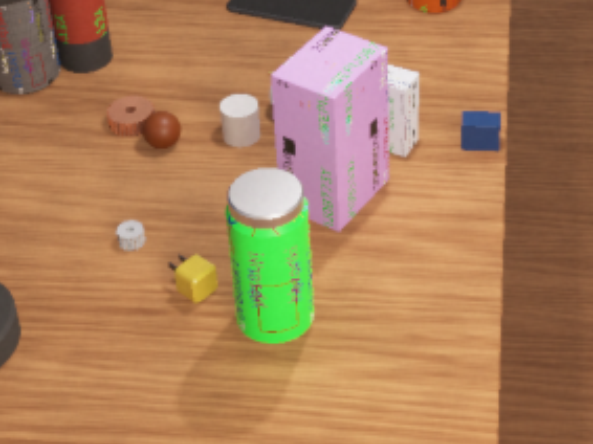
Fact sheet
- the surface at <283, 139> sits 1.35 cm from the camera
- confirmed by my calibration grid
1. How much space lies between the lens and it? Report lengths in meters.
That 1.35 cm doesn't fit this picture. I'd estimate 1.35 m.
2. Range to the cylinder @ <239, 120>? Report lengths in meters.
About 1.47 m.
